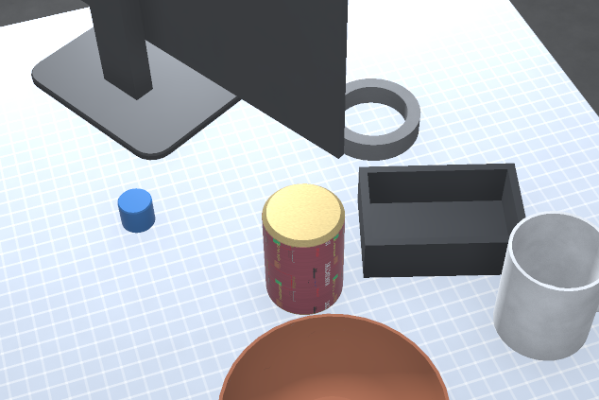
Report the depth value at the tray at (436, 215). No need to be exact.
107 cm
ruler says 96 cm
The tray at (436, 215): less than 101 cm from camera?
yes
